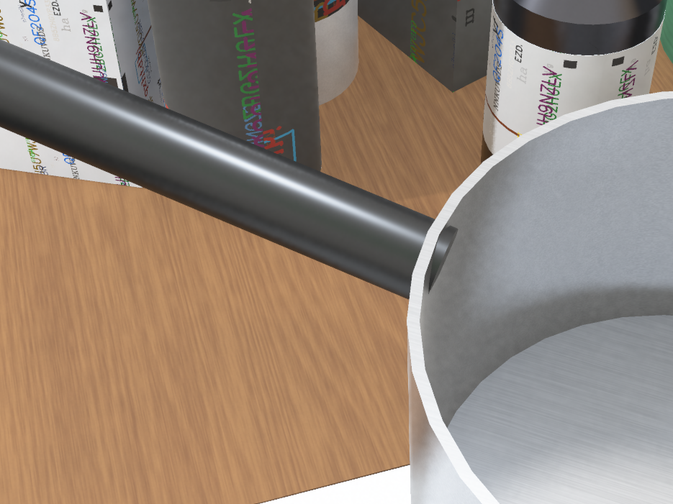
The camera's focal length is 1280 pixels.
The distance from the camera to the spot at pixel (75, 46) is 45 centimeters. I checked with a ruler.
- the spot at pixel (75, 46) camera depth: 45 centimeters
